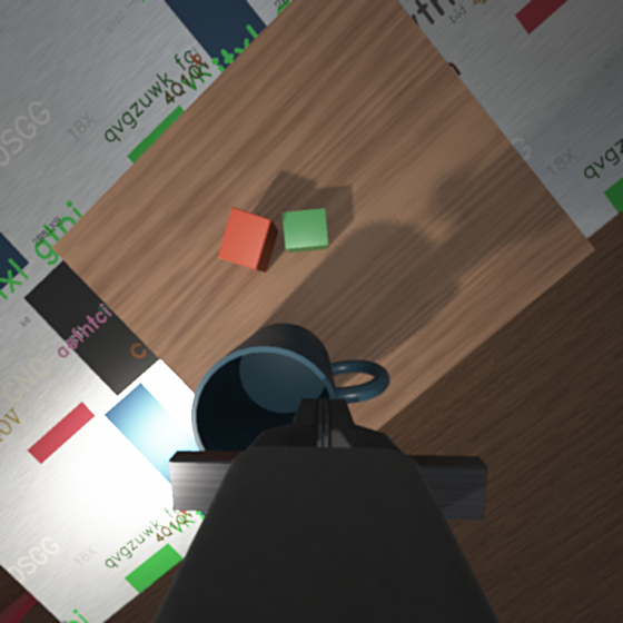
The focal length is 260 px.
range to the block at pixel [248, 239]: 18 cm
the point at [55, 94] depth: 20 cm
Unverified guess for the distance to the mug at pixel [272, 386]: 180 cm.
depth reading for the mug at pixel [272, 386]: 22 cm
